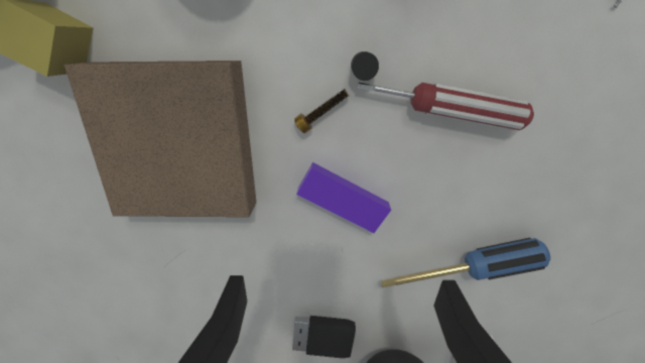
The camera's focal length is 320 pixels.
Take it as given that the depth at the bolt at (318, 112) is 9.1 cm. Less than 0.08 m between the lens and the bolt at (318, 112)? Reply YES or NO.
NO.
